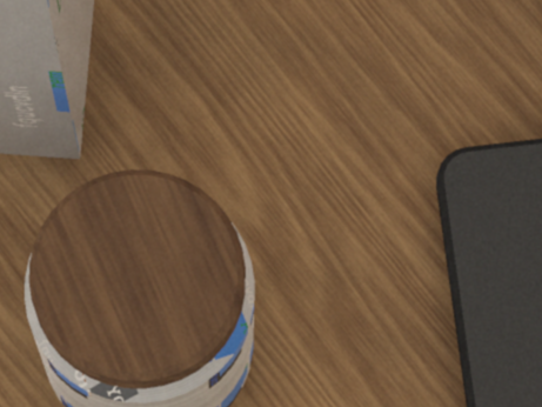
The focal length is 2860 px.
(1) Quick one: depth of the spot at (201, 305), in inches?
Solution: The camera is 29.3 inches from the spot at (201, 305).
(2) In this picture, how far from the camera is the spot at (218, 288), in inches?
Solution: Estimated at 29.3 inches.
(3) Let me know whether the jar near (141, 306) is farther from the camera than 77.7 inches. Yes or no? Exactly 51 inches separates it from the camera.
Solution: no
